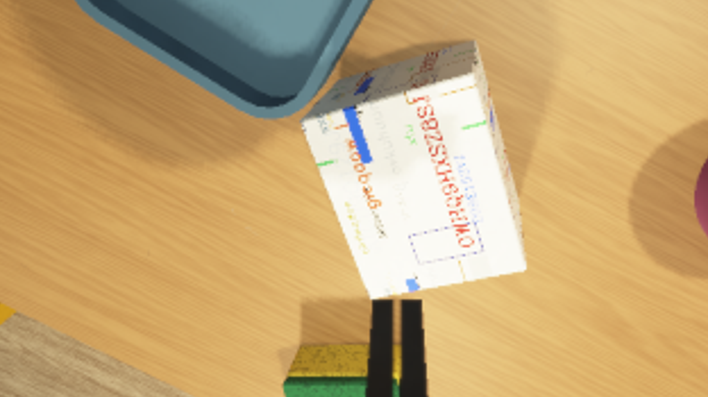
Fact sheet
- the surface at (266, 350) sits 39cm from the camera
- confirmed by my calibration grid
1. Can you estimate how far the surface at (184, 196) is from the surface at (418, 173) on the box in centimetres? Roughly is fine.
17
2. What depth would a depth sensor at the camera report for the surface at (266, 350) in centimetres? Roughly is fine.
39
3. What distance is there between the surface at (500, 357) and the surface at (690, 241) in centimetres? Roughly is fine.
13
